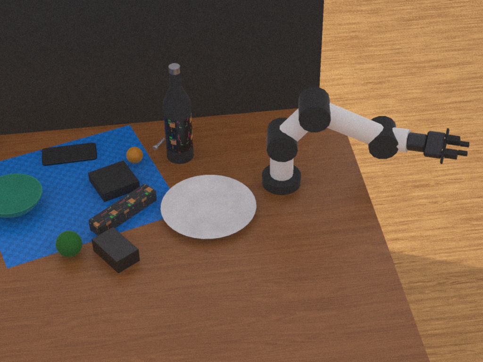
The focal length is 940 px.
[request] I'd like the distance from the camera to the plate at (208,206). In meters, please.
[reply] 2.48 m
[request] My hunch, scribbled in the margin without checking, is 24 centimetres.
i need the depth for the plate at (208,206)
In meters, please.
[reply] 2.48 m
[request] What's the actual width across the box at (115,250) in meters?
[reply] 0.07 m
